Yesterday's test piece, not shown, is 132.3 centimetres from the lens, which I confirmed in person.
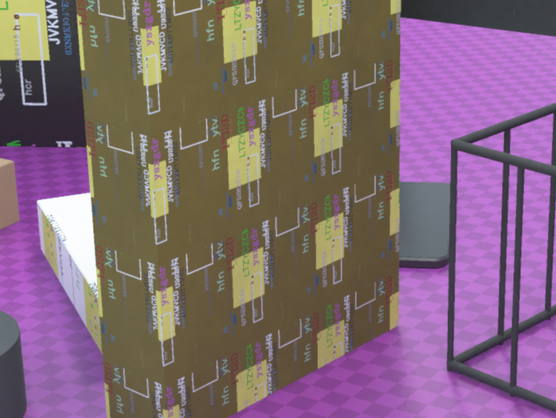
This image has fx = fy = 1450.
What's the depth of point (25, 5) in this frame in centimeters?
125 centimetres.
